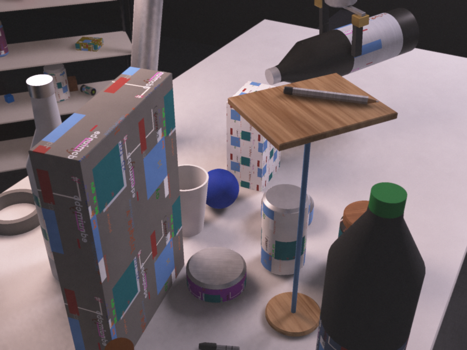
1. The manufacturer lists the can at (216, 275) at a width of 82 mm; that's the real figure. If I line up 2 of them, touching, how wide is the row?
164 mm
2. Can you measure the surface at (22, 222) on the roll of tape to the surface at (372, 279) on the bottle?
610 mm
